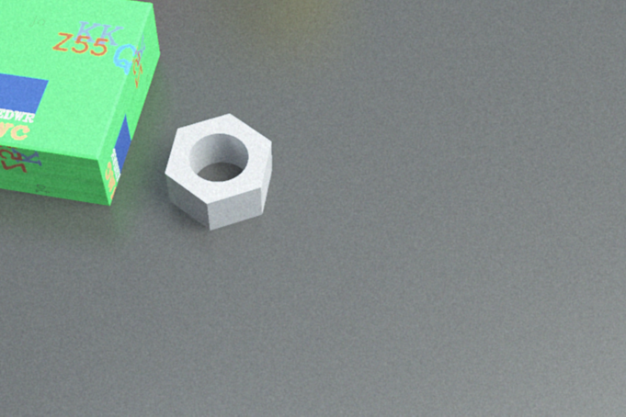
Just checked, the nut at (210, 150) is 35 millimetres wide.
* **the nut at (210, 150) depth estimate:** 360 millimetres
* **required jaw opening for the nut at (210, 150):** 35 millimetres
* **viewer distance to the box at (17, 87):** 349 millimetres
